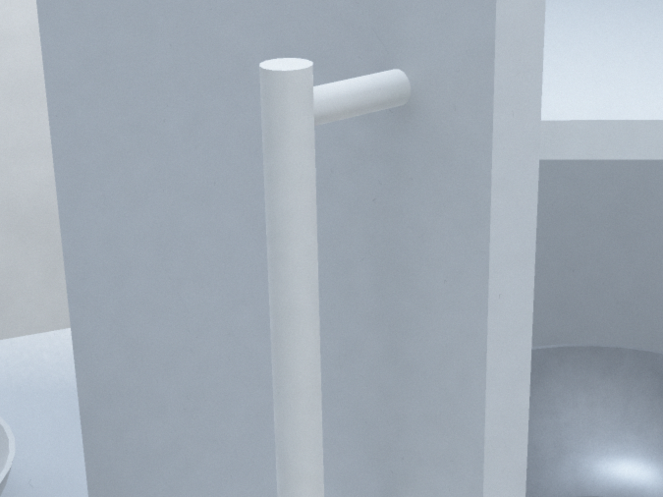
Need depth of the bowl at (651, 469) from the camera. 67.3 cm
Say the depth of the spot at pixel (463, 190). 27.9 cm
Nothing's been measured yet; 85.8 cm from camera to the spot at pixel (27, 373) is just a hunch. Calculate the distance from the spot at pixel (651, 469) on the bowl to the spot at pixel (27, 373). 40.2 cm
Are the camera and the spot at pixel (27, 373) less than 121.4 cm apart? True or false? True
